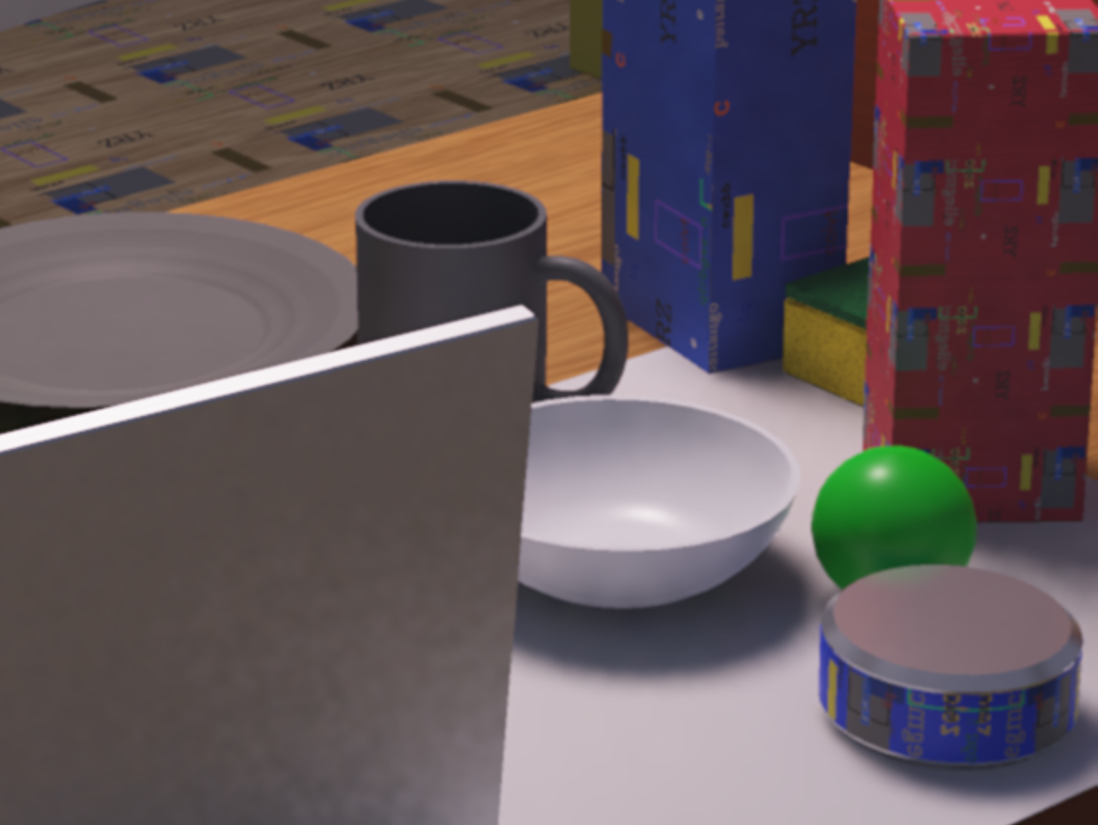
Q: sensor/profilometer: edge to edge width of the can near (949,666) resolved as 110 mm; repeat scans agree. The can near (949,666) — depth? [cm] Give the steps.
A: Actual size ~ 11.0 cm (from the question)
Edge pixels: (820, 662), (1080, 672)
Size in the image = sqrt((1080 - 820)**2 + (672 - 662)**2) = 260 px
Focal length ~ 3140 px
Distance from the camera = focal length * actual size / size in the image = 3140 * 11.0 / 260 = 132.8 cm
